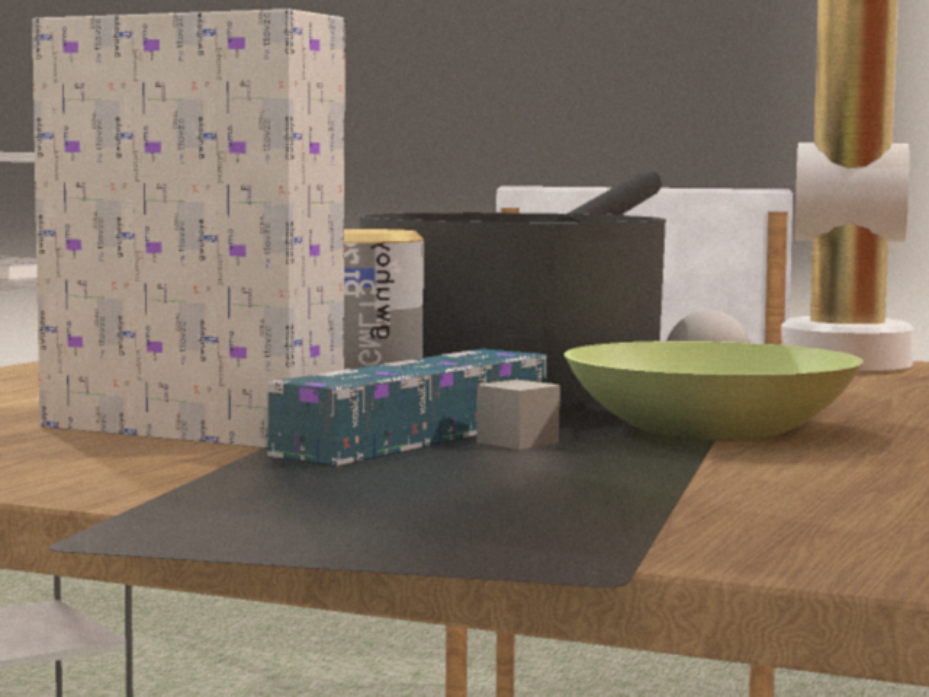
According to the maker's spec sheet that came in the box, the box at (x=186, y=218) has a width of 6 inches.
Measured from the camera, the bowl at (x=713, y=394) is 32 inches away.
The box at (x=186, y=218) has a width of 6 inches.
